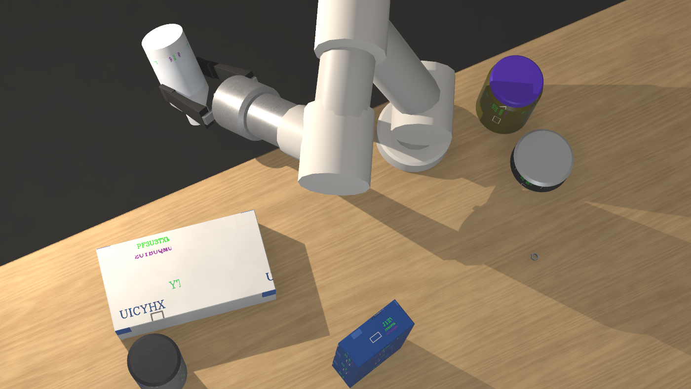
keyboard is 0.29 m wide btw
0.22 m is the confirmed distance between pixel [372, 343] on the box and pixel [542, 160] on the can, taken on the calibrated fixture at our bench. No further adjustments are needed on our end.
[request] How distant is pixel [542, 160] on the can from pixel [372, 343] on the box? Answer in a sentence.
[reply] It comes to 0.22 m.
